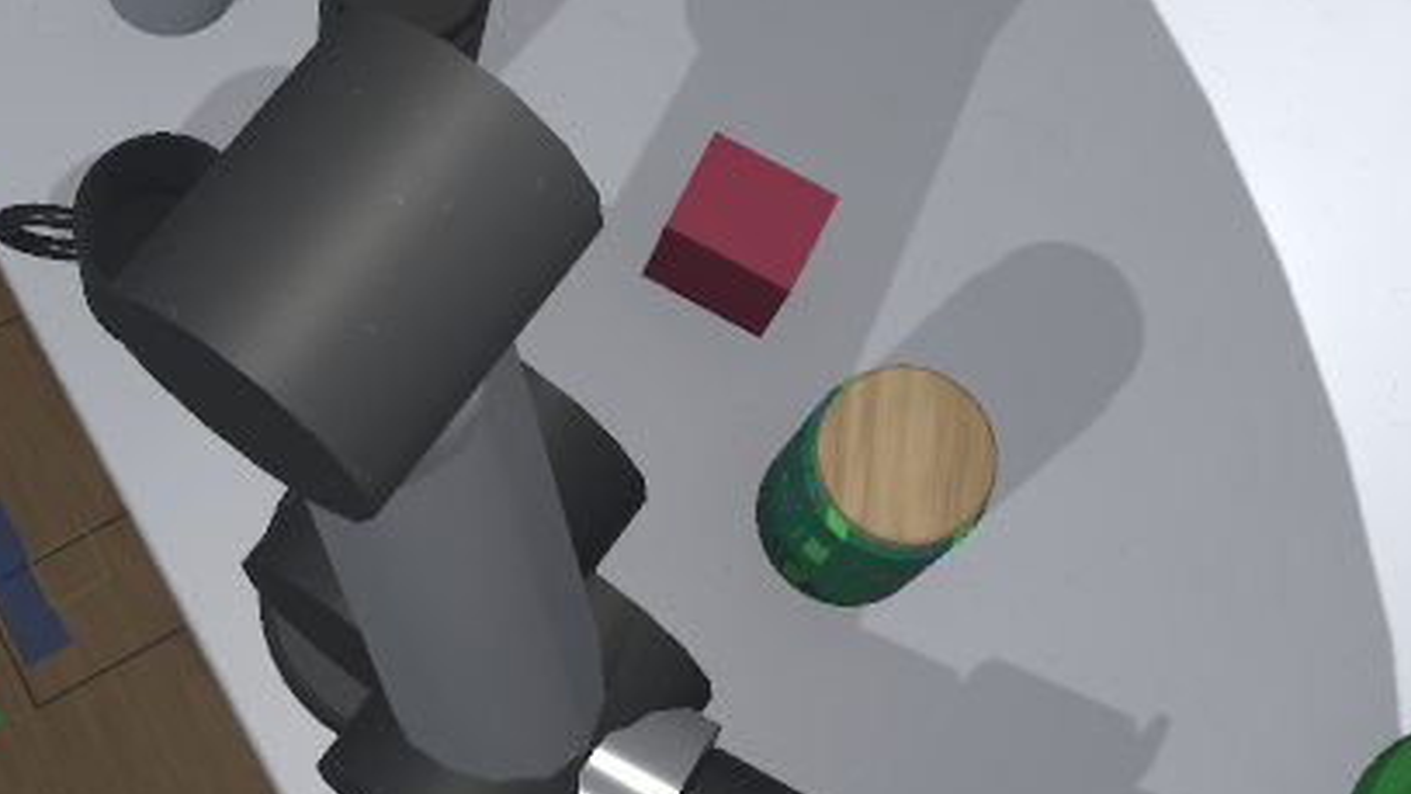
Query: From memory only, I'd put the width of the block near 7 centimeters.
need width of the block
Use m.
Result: Roughly 0.06 metres.
